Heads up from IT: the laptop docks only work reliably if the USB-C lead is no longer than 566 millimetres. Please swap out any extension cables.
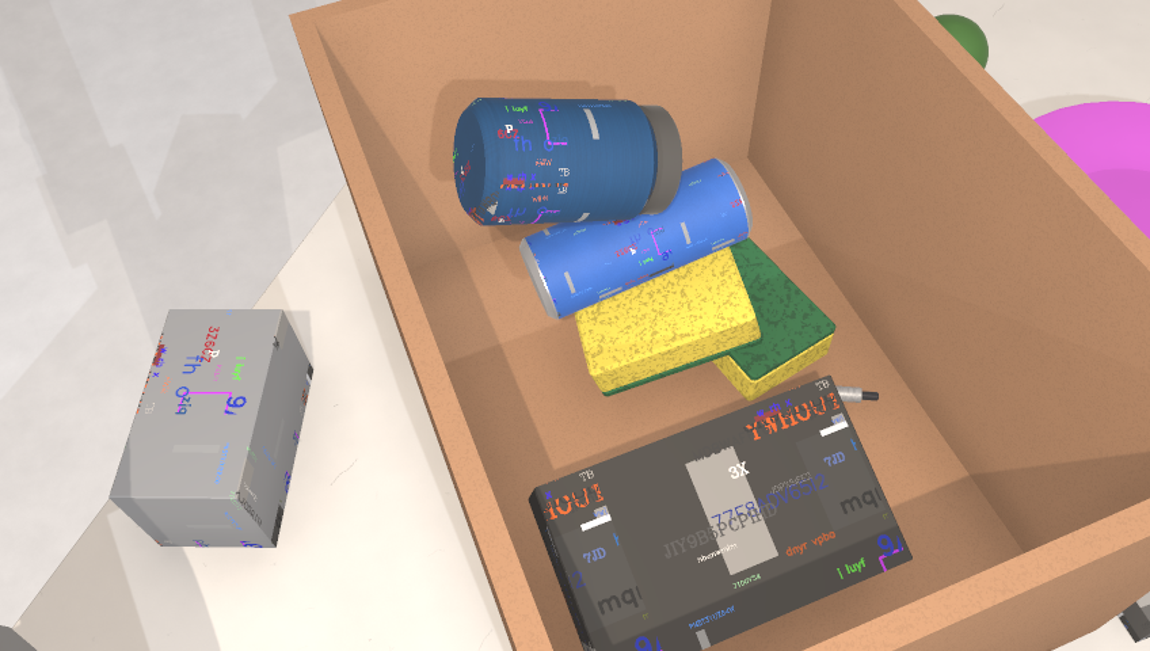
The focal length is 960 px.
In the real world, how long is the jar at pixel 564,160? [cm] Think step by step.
Distance from the camera ≈ 51.0 cm
Opposite edges: (453, 162), (681, 162)
Apparent size = 681 - 453 = 228 px
Physical size = distance from the camera · apparent size / focal length = 51.0 · 228 / 960 = 12.1 cm
